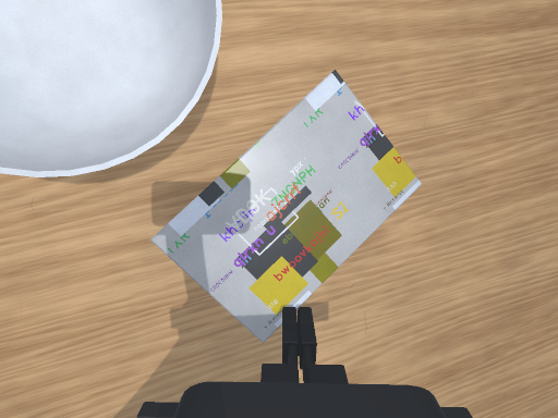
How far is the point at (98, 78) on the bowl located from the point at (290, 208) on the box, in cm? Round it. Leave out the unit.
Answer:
16
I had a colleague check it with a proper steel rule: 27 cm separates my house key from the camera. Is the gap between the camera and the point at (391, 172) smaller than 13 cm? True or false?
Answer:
false
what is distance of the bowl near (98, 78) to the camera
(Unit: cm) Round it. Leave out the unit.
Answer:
19
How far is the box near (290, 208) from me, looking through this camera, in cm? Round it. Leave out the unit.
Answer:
15
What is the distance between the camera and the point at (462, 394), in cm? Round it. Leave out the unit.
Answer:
28
